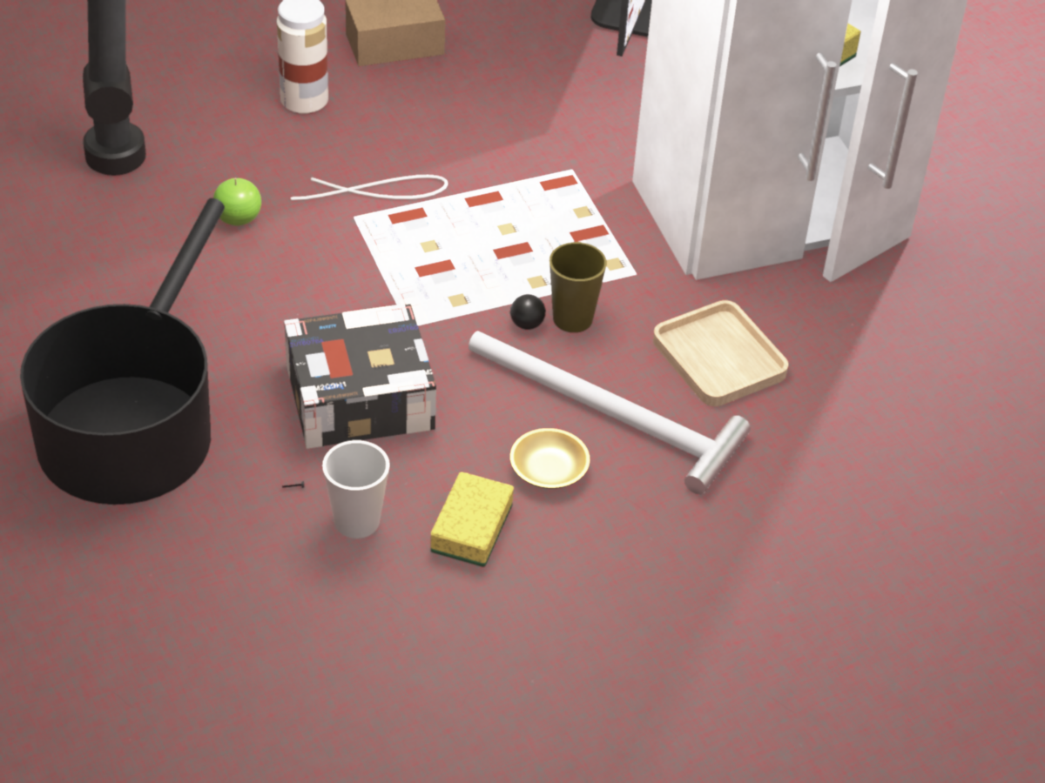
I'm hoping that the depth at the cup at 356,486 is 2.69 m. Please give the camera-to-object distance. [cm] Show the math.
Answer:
Actual span ≈ 10.6 cm
Edge pixels: (356, 440), (356, 538)
Span in pixels = 538 - 440 = 98 px
Focal length ≈ 2080 px
Distance from the camera = focal length * actual span / span in pixels = 2080 * 10.6 / 98 = 225.0 cm
